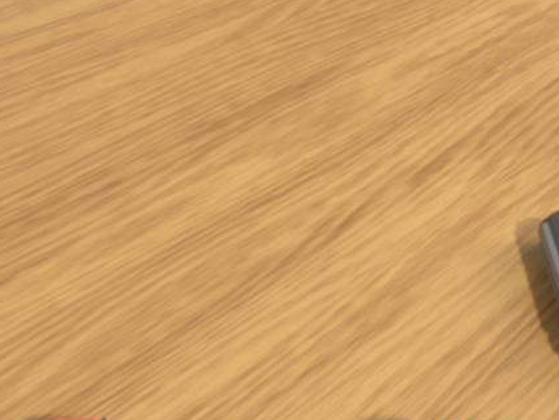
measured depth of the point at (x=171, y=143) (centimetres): 27.8
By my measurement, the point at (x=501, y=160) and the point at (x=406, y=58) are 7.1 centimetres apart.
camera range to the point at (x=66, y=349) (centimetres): 20.7
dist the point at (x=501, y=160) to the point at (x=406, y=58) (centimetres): 7.1
